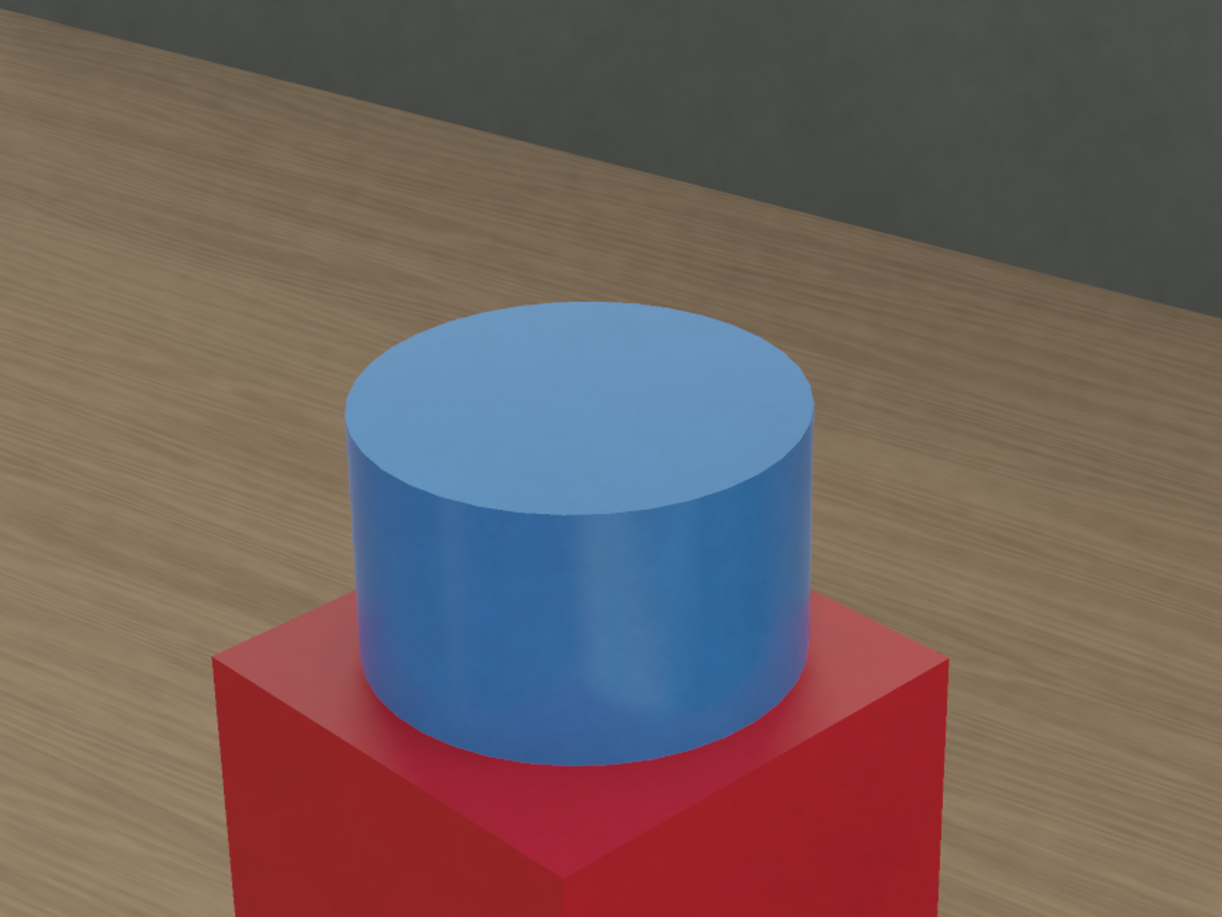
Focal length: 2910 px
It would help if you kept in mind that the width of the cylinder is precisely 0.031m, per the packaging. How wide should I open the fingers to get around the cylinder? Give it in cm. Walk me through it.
True size ≈ 3.1 cm (from the question)
There's nothing to calculate: the width is 3.1 cm.
